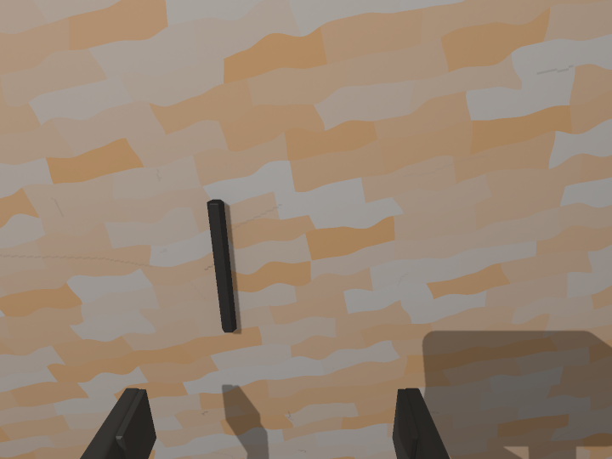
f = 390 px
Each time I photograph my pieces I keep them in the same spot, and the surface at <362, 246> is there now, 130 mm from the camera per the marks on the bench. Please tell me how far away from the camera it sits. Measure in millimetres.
130 mm

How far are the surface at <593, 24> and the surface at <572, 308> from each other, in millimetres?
92 mm

